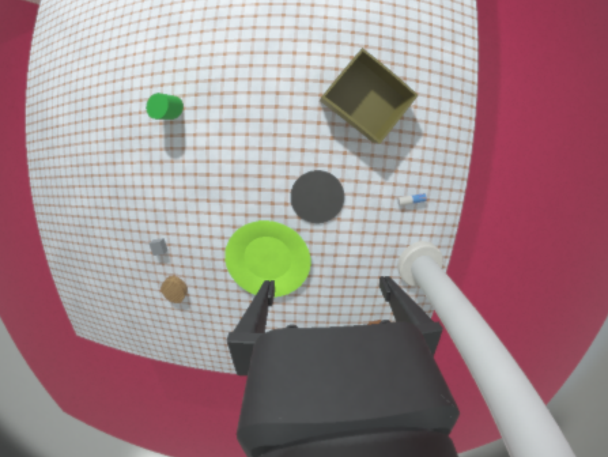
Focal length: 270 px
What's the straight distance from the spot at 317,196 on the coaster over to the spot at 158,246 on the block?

309 millimetres

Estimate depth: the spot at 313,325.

539 millimetres

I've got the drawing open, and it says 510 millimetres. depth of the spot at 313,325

510 millimetres

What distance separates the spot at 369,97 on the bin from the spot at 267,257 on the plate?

305 millimetres

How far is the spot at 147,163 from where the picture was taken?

397 millimetres

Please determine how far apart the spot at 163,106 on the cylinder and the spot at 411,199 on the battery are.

398 millimetres

